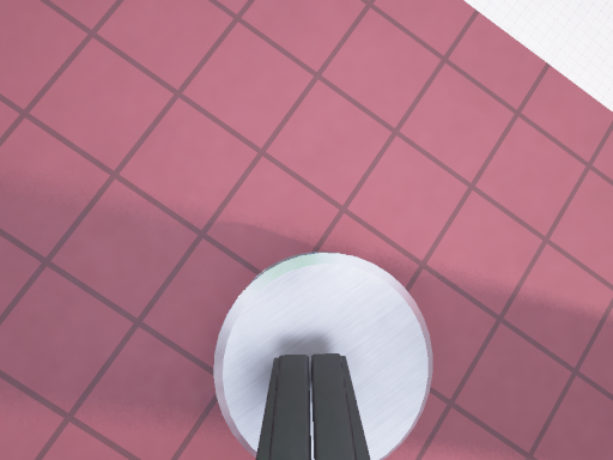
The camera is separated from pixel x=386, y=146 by 15 centimeters.
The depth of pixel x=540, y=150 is 16 centimeters.
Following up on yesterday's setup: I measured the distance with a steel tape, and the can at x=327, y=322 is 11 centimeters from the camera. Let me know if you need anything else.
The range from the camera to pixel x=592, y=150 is 16 centimeters.
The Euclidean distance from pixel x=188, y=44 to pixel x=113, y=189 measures 8 centimeters.
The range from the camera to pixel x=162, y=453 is 13 centimeters.
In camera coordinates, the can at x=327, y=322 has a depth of 11 centimeters.
